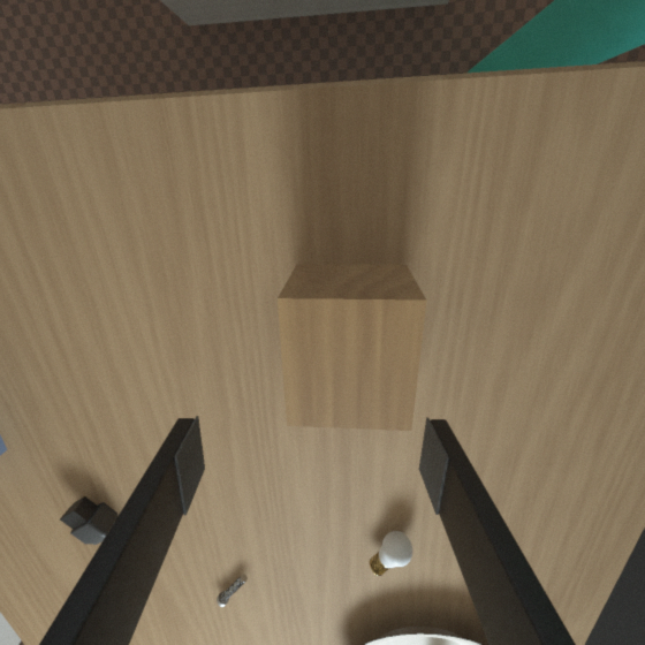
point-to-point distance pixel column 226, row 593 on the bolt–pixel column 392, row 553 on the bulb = 147 mm
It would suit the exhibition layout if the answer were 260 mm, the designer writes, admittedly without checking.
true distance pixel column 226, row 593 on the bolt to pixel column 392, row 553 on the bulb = 147 mm
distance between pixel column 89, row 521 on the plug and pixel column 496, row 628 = 263 mm
